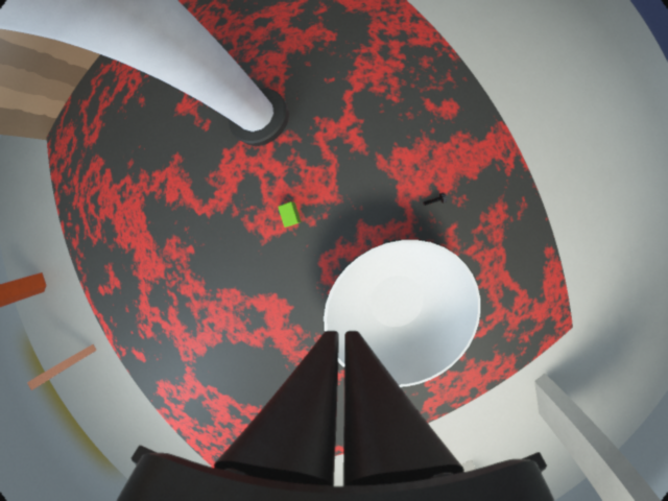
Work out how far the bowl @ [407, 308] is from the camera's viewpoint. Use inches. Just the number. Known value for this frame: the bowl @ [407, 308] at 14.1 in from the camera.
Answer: 14.1
